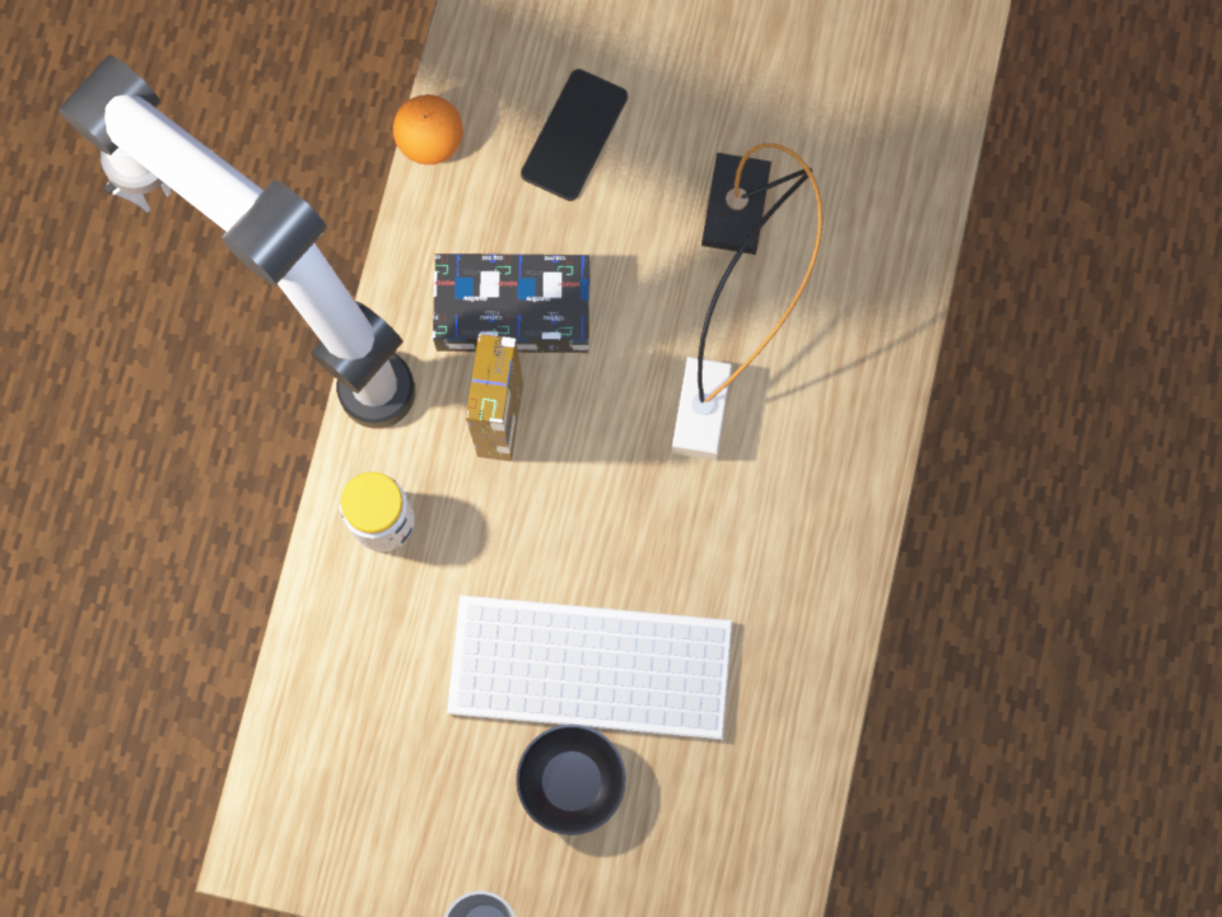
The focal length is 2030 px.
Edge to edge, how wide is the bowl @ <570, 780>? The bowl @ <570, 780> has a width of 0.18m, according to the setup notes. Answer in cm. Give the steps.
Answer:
Actual span = 18.0 cm (given)
Answer: 18.0 cm
